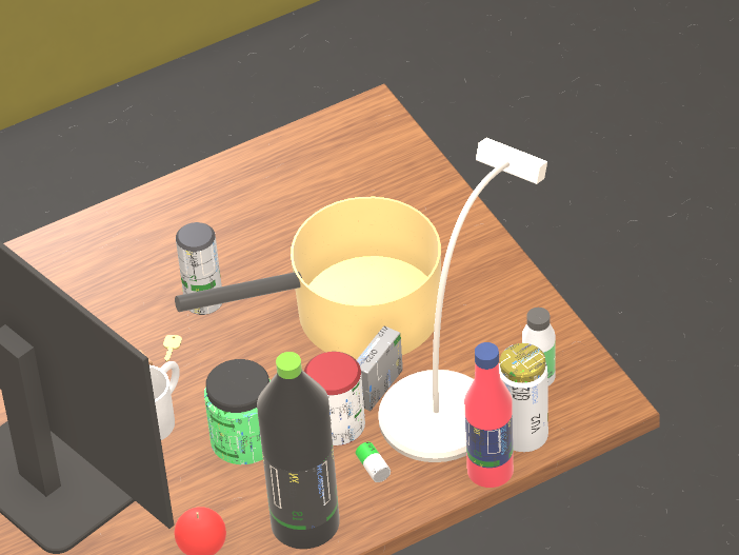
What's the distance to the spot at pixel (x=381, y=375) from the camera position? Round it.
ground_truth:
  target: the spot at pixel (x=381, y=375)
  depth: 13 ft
13 ft
